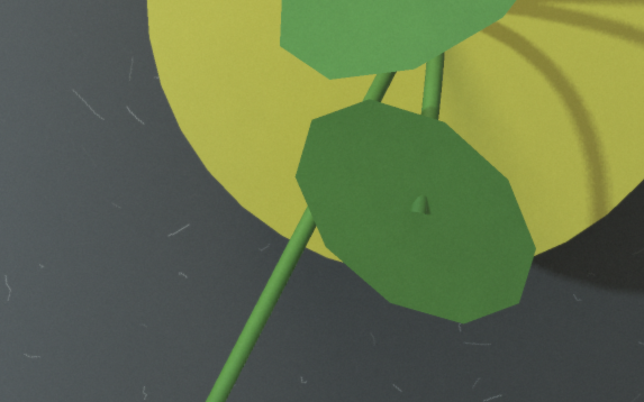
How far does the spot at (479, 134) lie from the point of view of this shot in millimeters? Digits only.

1088

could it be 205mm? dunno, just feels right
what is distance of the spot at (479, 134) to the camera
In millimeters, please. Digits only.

1088

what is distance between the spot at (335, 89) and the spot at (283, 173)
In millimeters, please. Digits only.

26

